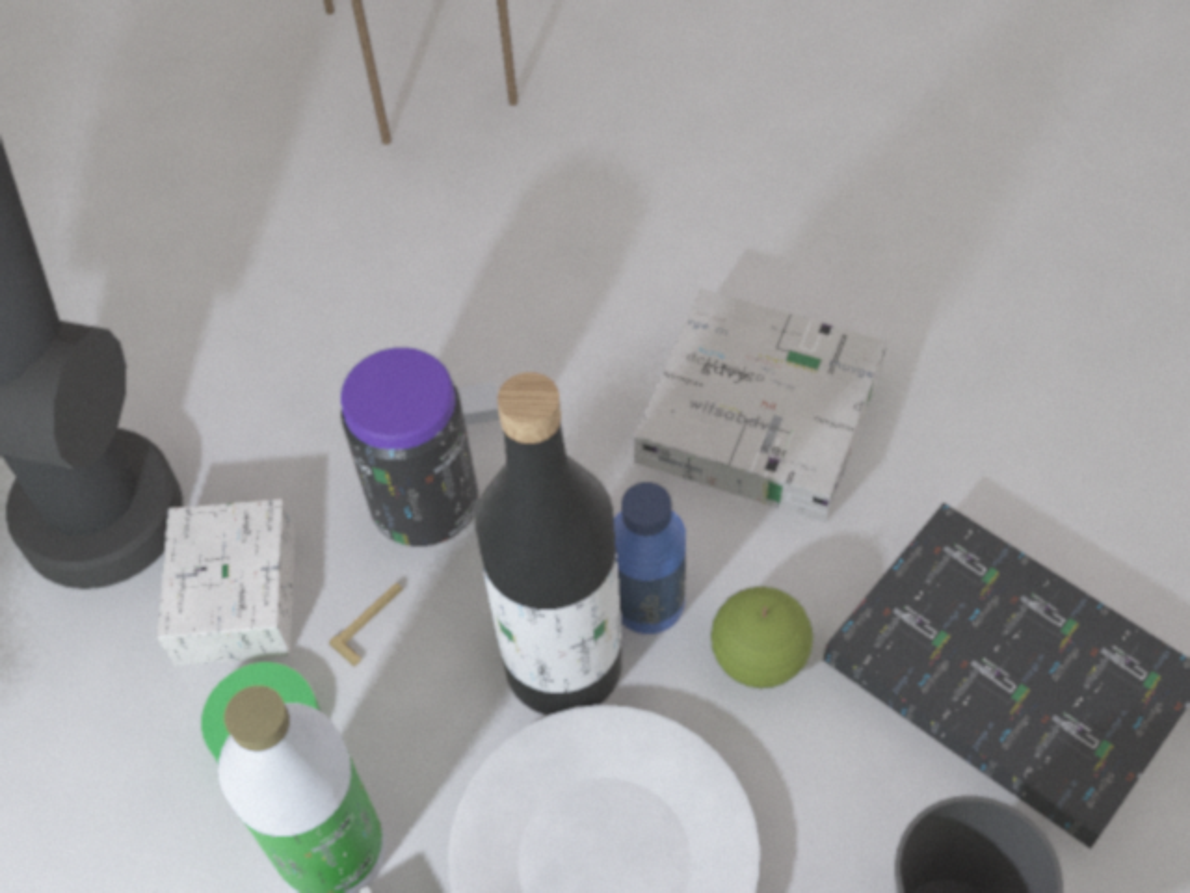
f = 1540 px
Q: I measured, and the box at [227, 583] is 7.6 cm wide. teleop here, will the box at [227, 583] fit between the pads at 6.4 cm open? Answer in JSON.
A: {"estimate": false}
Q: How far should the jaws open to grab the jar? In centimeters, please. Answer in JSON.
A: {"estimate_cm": 6.7}
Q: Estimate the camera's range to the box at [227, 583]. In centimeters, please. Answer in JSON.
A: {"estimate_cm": 91.5}
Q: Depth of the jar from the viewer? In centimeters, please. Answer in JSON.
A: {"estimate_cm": 87.1}
